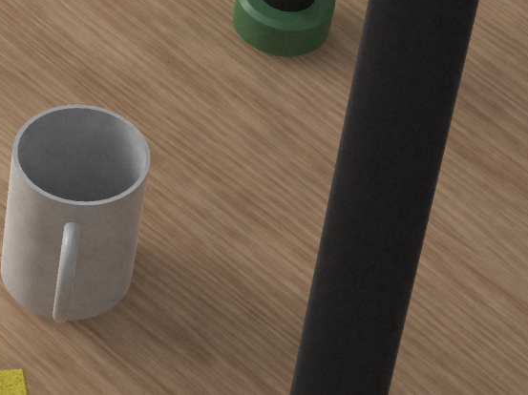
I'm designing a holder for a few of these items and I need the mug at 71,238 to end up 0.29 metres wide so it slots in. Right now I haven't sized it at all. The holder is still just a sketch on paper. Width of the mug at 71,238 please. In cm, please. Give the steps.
Distance: about 147.3 cm
Edges: (7, 207), (140, 220)
Apparent size = sqrt((140 - 7)^2 + (220 - 207)^2) = 134 px
Focal length: about 2310 px
Real size = distance * apparent size / focal length = 147.3 * 134 / 2310 = 8.5 cm
